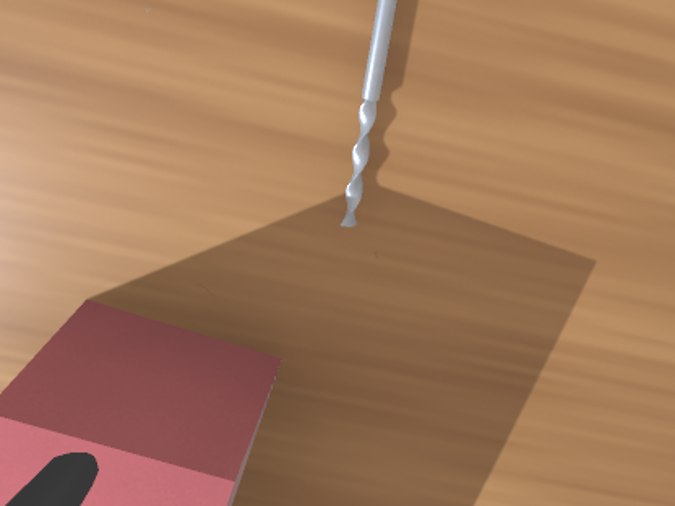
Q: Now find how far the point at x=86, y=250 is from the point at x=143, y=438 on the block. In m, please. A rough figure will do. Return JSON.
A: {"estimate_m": 0.05}
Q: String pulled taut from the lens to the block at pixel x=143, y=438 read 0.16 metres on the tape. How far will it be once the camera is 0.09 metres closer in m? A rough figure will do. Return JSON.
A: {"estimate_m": 0.07}
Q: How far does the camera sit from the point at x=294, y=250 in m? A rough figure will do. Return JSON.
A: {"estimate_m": 0.18}
